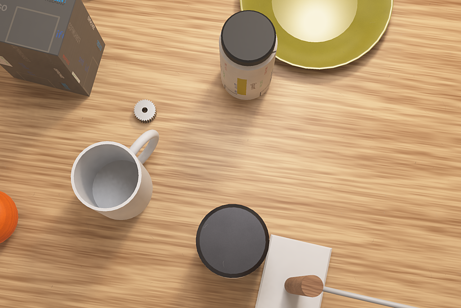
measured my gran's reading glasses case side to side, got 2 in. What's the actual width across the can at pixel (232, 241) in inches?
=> 2.9 in
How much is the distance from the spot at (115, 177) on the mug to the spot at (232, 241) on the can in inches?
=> 7.5 in
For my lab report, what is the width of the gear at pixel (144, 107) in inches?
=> 1 in
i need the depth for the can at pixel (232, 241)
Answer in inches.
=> 27.2 in
